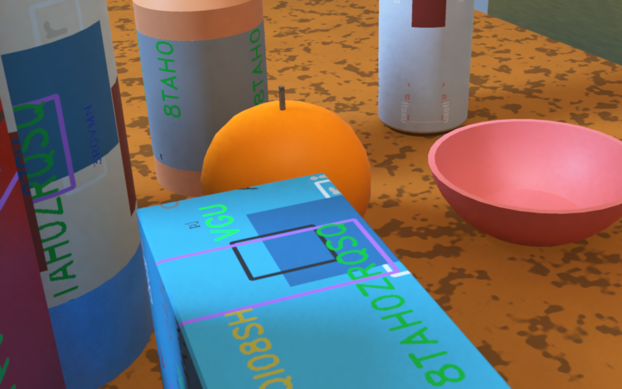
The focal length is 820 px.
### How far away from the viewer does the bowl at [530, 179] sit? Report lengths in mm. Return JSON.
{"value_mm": 408}

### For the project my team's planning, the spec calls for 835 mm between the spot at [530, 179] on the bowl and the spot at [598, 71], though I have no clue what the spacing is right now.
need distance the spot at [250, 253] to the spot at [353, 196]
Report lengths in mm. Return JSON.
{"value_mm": 113}

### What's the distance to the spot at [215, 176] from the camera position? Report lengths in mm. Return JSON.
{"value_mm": 332}

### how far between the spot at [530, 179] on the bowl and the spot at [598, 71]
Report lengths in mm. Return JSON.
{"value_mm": 192}

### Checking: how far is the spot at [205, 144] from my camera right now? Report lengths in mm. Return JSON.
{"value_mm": 404}

